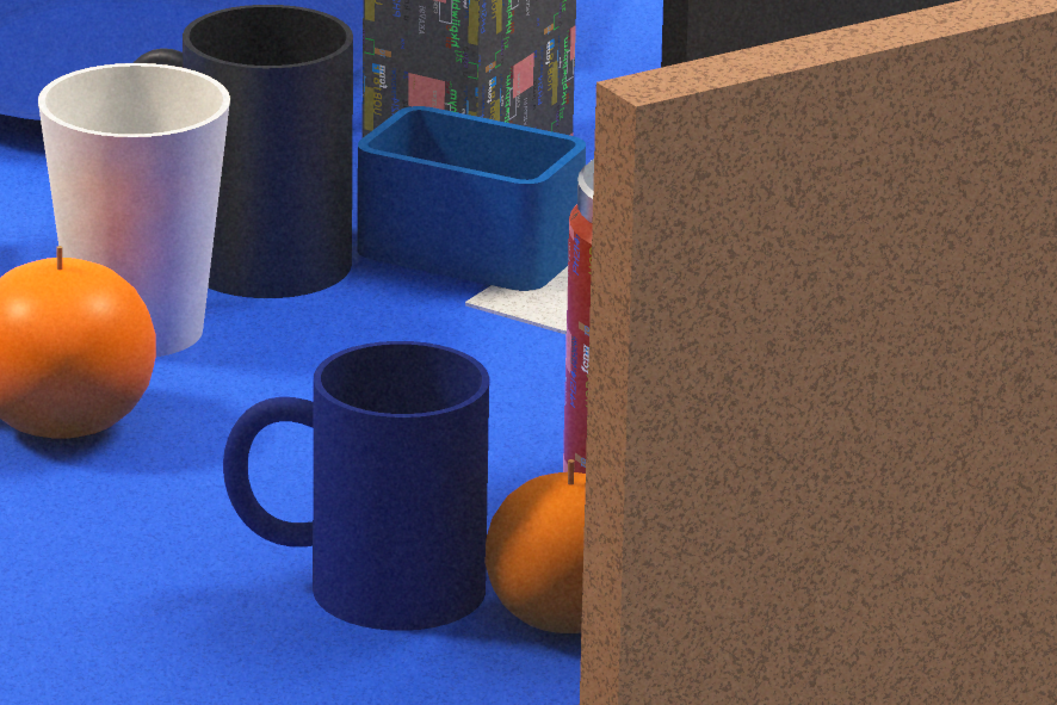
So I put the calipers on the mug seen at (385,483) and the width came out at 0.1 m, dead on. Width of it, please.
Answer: 0.1 m
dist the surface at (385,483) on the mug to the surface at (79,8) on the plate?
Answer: 0.6 m
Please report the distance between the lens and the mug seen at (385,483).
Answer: 1.9 m
